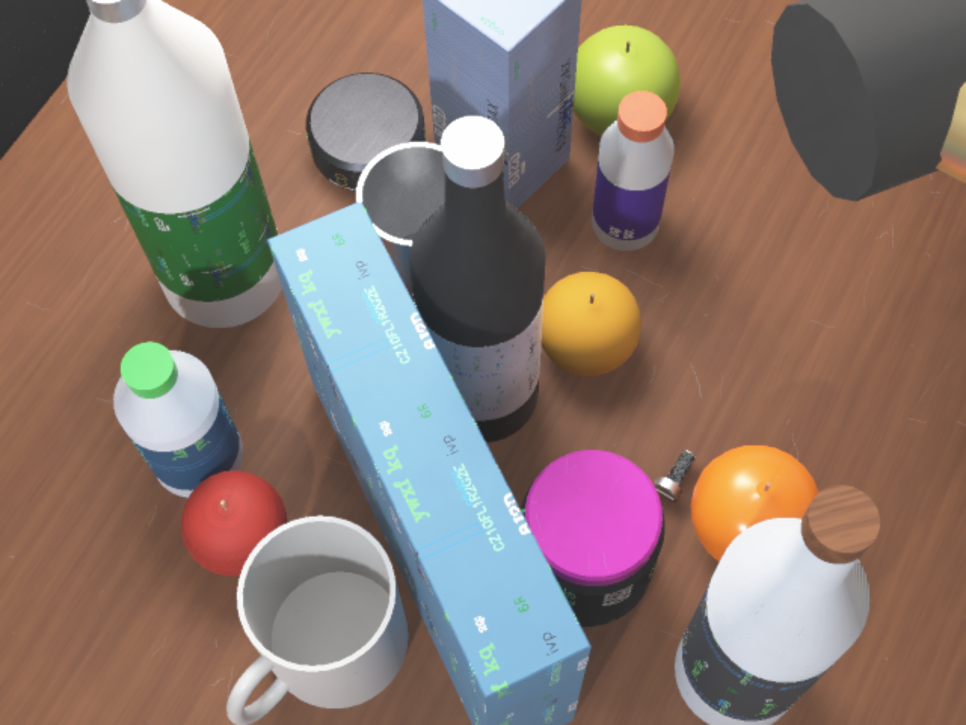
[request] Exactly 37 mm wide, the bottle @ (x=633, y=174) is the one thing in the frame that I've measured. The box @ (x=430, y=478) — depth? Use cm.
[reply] 56.3
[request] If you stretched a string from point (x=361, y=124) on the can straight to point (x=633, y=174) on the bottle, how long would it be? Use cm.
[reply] 17
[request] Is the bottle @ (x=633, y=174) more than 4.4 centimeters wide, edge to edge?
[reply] No.
